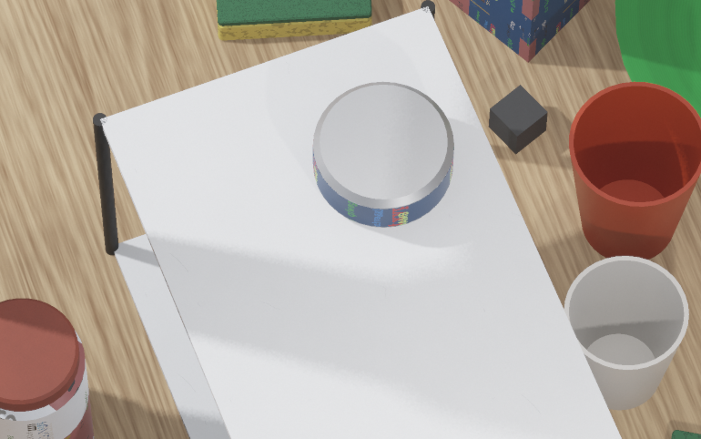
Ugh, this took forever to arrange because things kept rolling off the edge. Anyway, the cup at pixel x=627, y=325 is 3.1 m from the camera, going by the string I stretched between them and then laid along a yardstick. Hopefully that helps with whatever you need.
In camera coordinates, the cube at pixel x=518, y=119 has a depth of 3.15 m.
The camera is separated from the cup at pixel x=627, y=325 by 3.1 m.
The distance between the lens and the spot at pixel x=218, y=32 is 3.19 m.
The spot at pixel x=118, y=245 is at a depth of 3.13 m.
